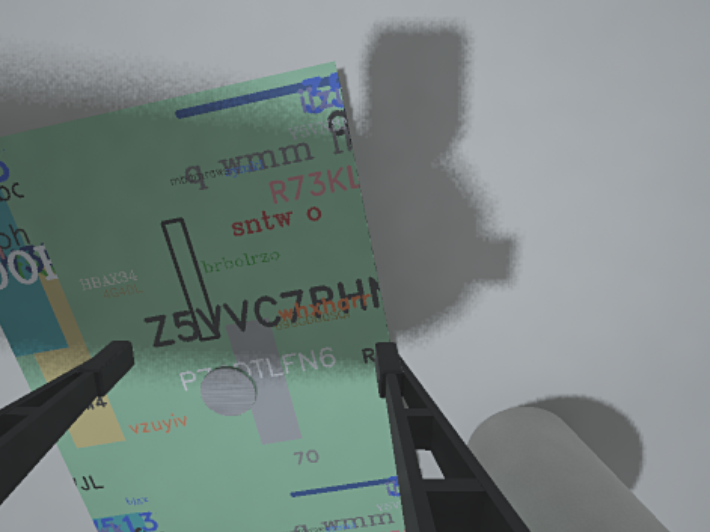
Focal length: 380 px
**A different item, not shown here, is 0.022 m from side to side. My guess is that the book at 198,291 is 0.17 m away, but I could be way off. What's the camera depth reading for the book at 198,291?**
0.15 m

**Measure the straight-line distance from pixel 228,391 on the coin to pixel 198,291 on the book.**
0.045 m

